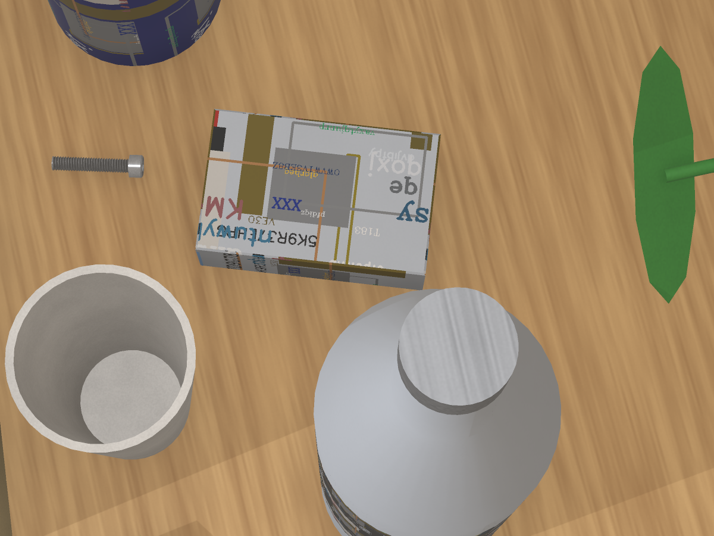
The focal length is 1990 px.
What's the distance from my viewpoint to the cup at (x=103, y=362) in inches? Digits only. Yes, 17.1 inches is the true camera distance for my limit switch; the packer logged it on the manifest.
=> 31.4
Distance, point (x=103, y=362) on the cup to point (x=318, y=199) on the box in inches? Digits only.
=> 4.3
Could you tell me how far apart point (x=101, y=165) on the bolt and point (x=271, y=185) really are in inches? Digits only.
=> 3
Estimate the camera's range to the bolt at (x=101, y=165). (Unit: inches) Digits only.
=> 31.9
